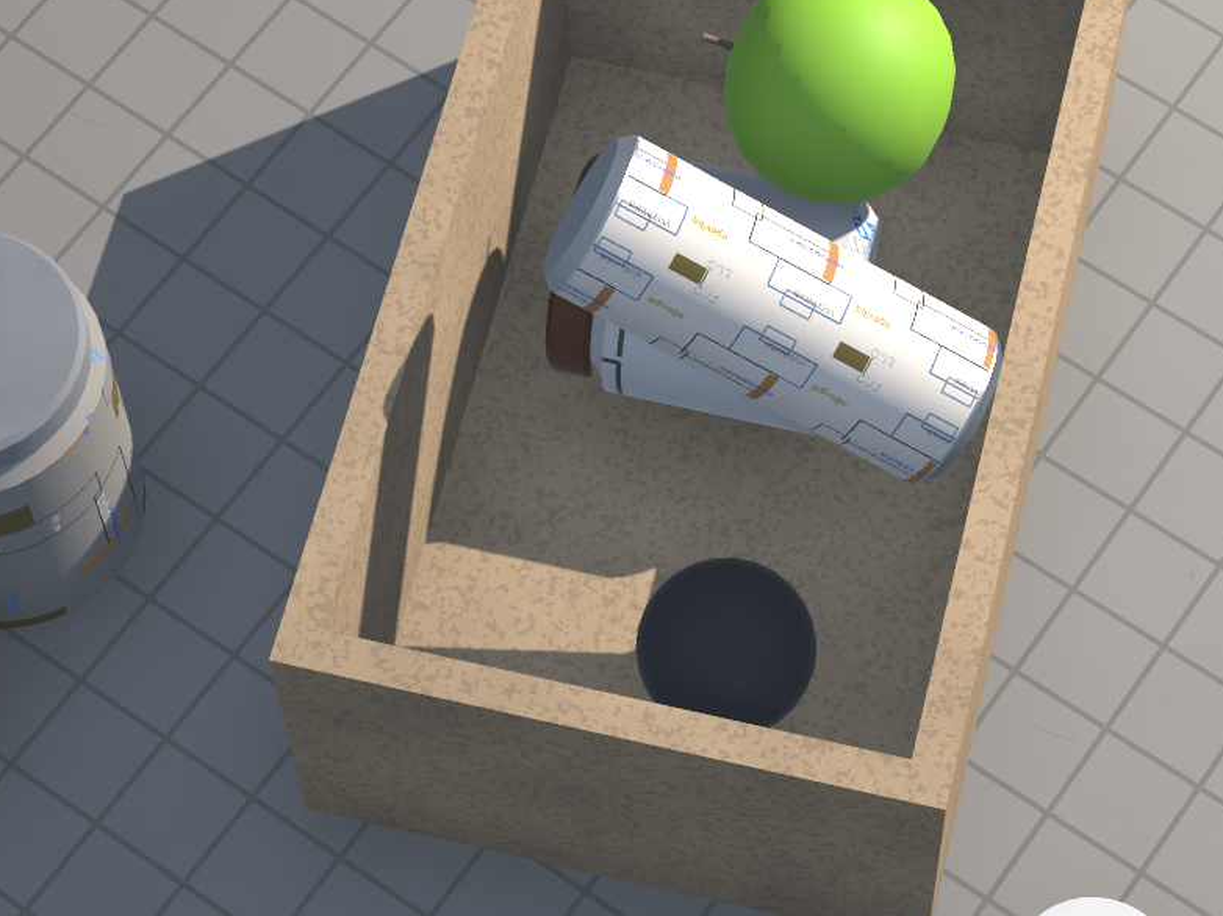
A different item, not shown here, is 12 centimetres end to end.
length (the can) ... 13.8 centimetres
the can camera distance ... 117.8 centimetres
